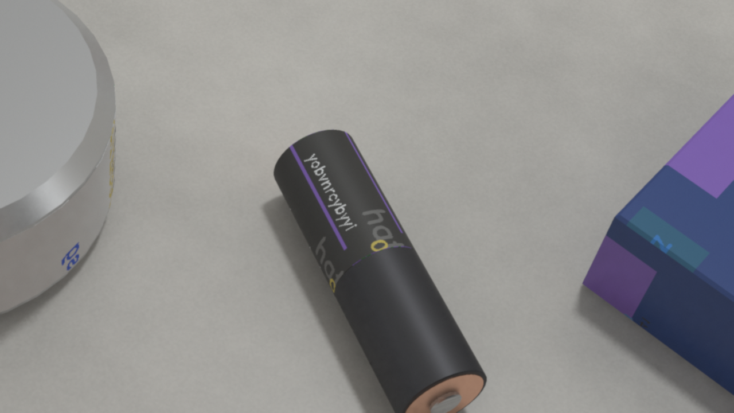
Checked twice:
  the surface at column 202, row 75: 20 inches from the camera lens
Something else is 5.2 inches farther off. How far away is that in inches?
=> 25.2
